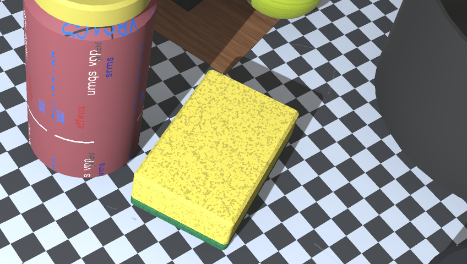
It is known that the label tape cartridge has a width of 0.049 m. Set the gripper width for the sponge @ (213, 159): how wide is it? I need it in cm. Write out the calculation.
Distance from the camera ≈ 52.0 cm
Endpoints: (166, 129), (262, 185)
Apparent span = √((262 - 166)² + (185 - 129)²) = 111 px
Focal length ≈ 840 px
Real span = distance from the camera × apparent span / focal length = 52.0 × 111 / 840 = 6.9 cm
